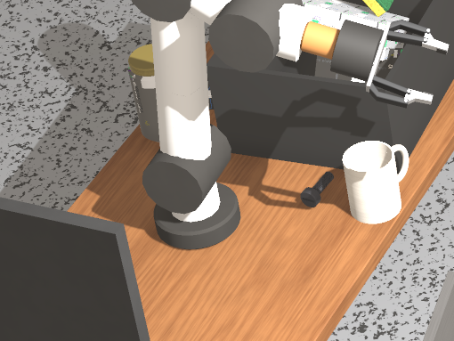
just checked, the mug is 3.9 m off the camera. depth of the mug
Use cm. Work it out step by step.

Distance = 390.0 cm (from the question)
There's nothing to calculate: the depth is 390.0 cm.
